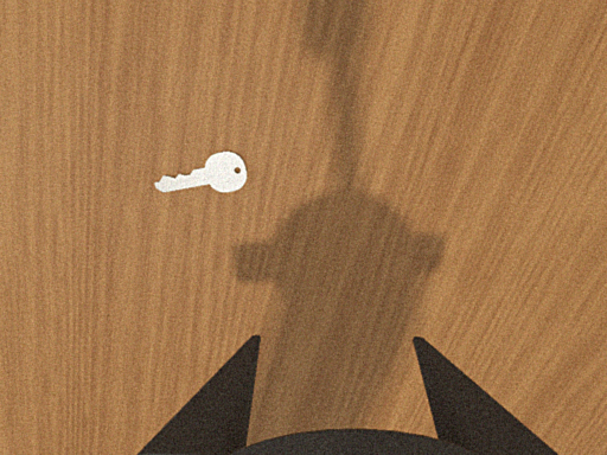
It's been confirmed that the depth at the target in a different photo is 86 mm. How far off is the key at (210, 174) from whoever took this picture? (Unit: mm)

177

